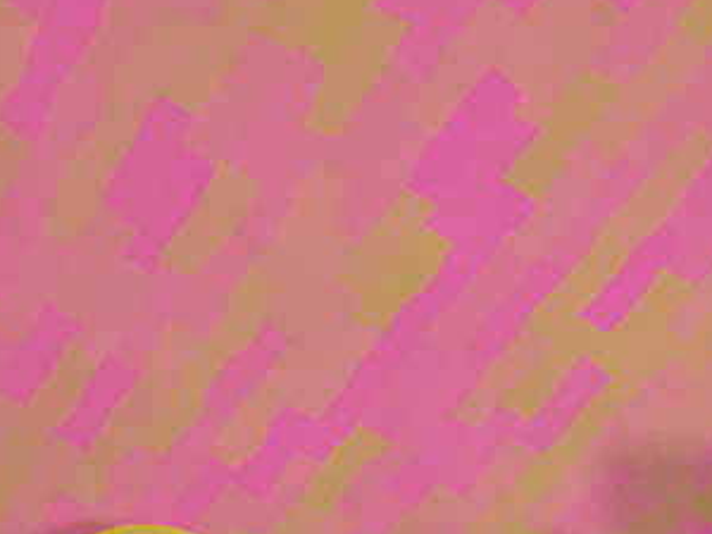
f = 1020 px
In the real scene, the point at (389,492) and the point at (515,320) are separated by 10.1 centimetres, point to point.
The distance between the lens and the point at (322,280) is 40.7 centimetres.
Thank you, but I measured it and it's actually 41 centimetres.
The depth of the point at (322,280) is 41 centimetres.
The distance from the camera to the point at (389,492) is 45.3 centimetres.
